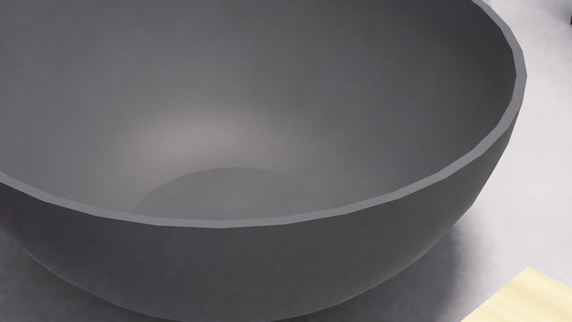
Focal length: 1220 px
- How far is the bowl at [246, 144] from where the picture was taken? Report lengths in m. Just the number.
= 0.429
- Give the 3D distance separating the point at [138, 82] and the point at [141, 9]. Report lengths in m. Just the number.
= 0.026
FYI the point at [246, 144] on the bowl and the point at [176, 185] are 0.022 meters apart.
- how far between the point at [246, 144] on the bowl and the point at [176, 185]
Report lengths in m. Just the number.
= 0.022
